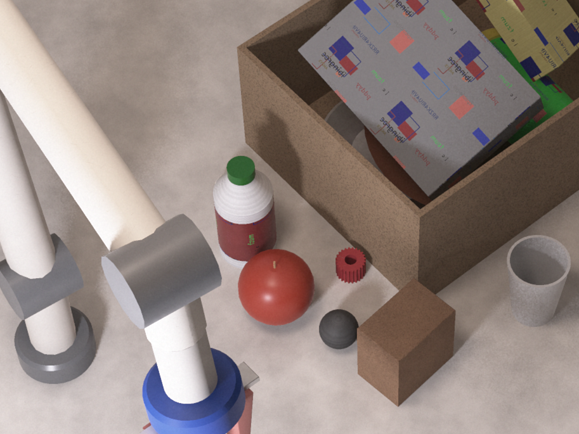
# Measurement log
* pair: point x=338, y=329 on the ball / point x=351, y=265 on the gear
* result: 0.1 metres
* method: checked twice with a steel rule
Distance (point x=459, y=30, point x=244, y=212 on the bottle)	0.3 metres
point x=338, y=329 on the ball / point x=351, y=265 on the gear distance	0.1 metres
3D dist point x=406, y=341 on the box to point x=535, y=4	0.4 metres
